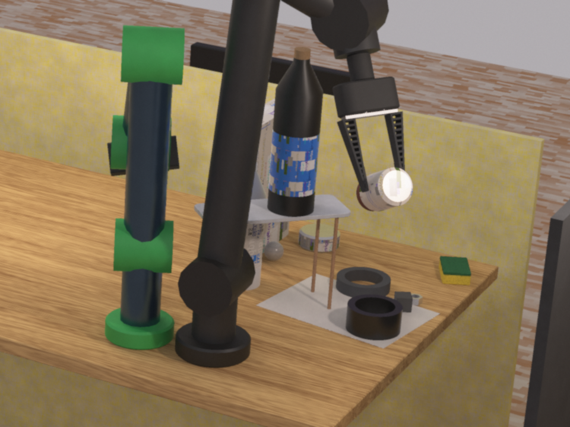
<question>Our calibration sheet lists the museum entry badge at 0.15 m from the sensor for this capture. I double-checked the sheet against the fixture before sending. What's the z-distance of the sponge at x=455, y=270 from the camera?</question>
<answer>Around 3.77 m.</answer>
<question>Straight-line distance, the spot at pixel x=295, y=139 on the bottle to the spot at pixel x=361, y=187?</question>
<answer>Somewhere around 0.32 m.</answer>
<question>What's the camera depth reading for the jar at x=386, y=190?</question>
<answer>Estimated at 3.12 m.</answer>
